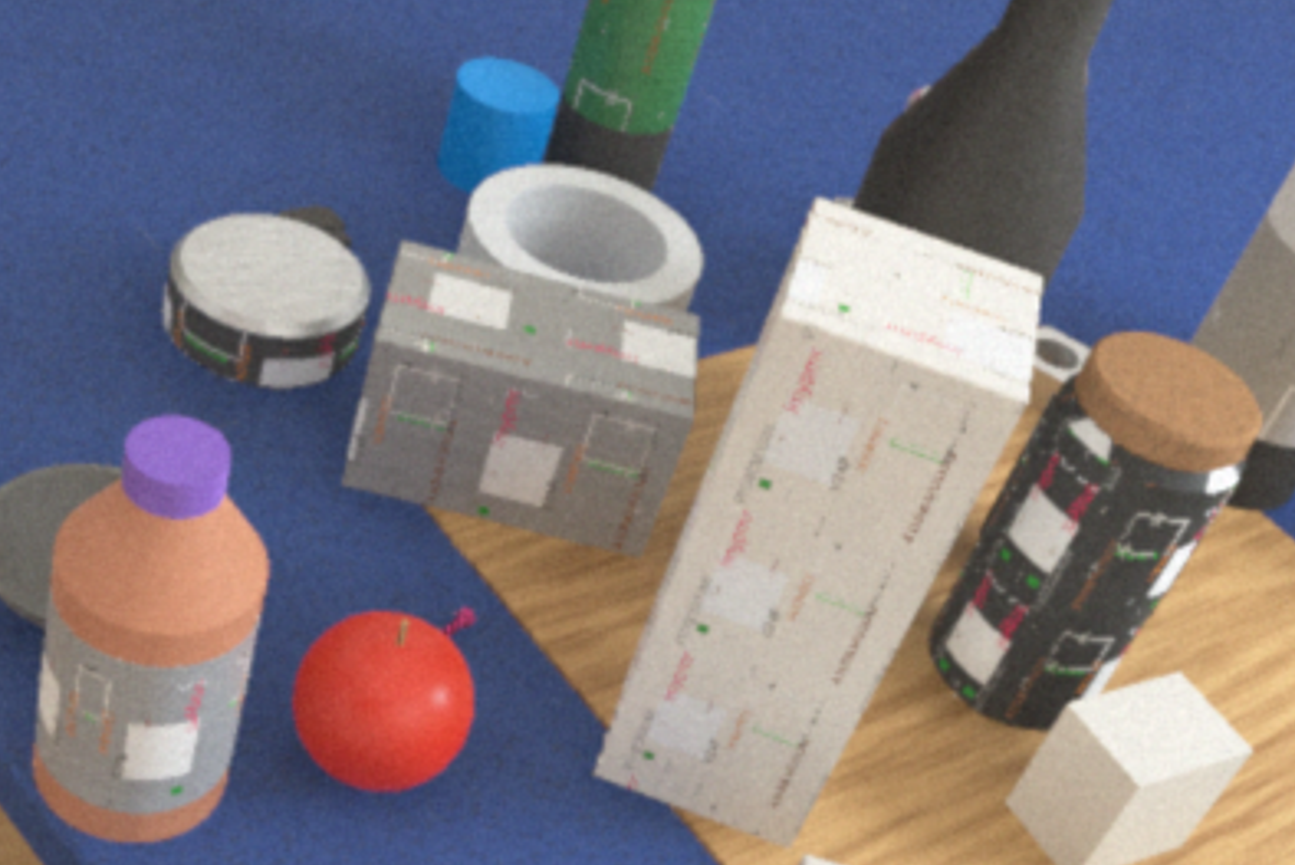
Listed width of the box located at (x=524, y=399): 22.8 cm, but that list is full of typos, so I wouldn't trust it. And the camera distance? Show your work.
Real size ~ 12.4 cm
Opposite edges: (369, 362), (685, 441)
Size in pixels = sqrt((685 - 369)**2 + (441 - 362)**2) = 326 px
Focal length ~ 1880 px
Depth = focal length * real size / size in pixels = 1880 * 12.4 / 326 = 71.5 cm
